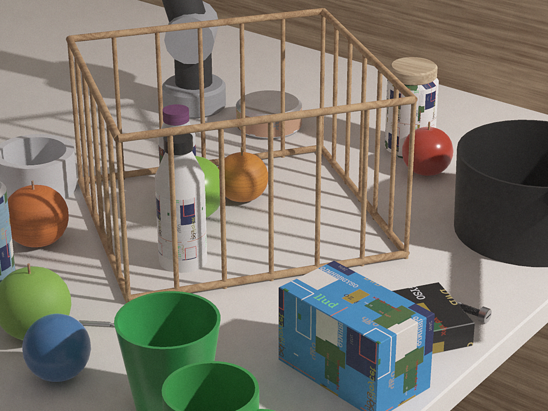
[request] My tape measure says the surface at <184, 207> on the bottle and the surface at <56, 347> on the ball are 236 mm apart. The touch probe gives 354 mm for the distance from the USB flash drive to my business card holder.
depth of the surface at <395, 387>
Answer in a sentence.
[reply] That's 1156 mm.
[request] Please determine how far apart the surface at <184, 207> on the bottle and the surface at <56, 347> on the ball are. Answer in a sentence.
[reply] I'll go with the given 236 mm.
